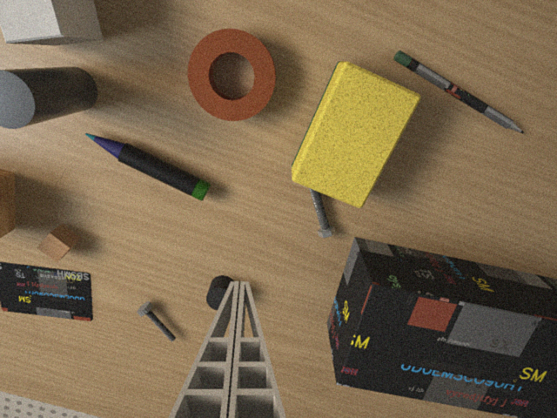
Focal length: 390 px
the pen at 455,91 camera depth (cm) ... 28.1
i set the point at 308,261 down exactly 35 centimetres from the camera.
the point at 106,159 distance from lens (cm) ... 31.8
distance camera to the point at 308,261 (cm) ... 35
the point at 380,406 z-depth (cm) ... 41.3
